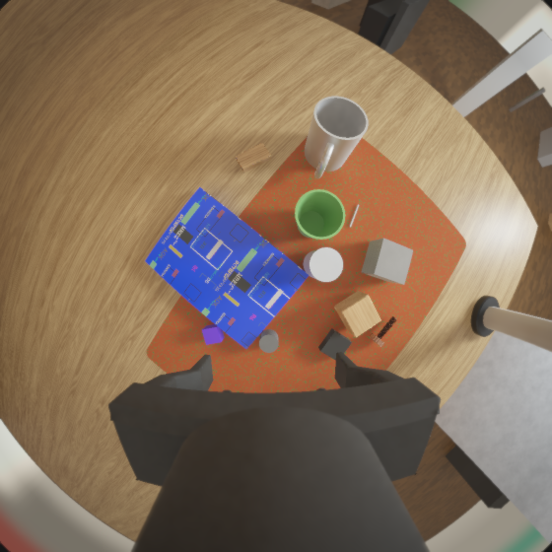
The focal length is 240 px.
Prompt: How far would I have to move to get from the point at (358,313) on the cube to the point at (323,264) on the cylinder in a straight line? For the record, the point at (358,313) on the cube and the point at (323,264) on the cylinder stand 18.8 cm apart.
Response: You said it's 18.8 cm.

